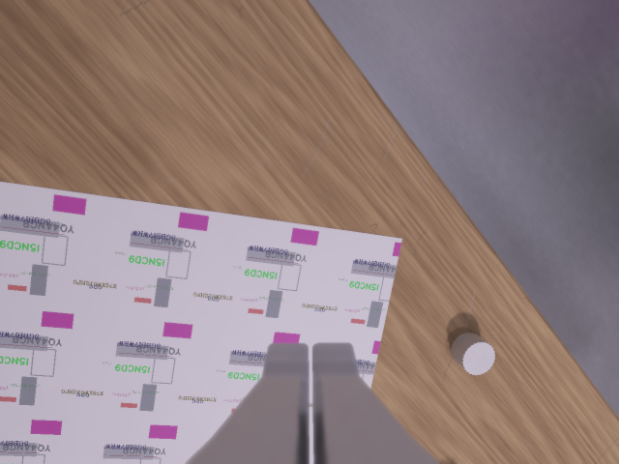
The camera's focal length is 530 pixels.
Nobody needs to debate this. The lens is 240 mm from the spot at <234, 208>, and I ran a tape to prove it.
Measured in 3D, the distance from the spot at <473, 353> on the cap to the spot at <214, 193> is 151 mm.
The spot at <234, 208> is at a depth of 240 mm.
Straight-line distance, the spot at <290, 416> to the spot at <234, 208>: 159 mm.
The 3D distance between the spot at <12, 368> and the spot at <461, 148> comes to 823 mm.
